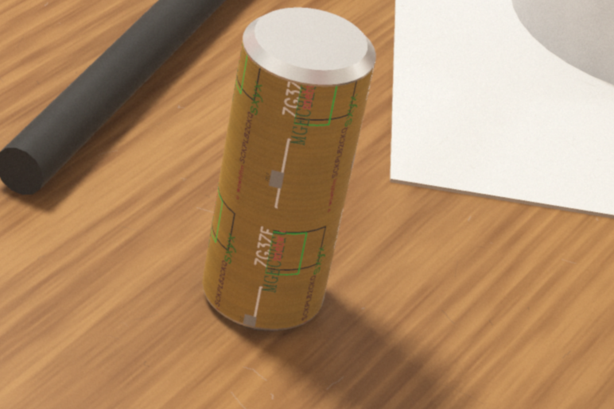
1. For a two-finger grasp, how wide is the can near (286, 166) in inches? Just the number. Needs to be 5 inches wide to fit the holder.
2
